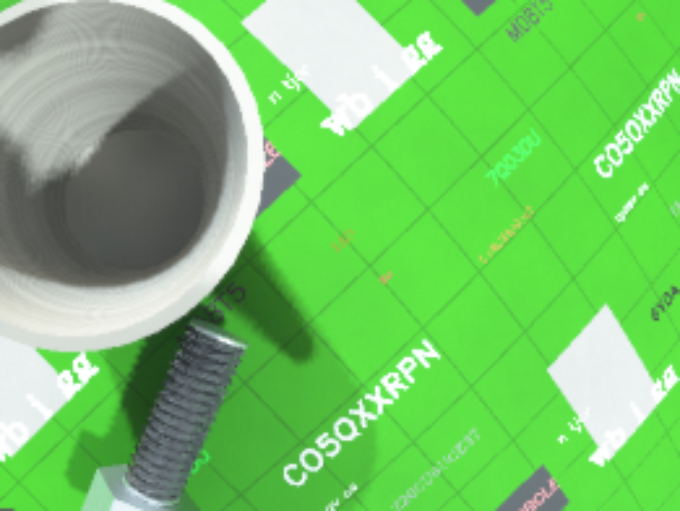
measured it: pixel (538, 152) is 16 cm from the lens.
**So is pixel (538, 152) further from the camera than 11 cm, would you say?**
yep

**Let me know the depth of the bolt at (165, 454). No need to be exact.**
12 cm

